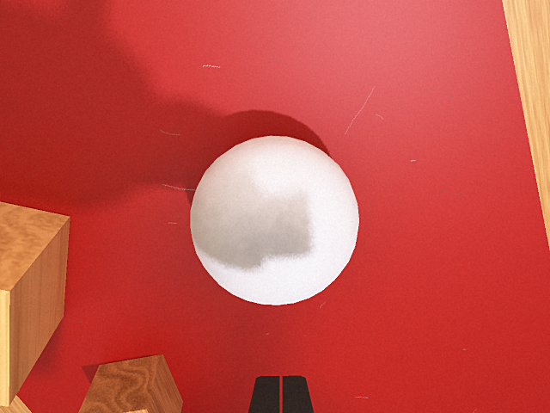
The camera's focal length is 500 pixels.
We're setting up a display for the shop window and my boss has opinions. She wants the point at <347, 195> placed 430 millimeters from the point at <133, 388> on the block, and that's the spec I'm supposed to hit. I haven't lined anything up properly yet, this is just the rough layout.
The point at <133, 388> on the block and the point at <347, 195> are 158 millimeters apart.
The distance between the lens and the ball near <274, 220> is 167 millimeters.
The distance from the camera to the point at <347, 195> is 183 millimeters.
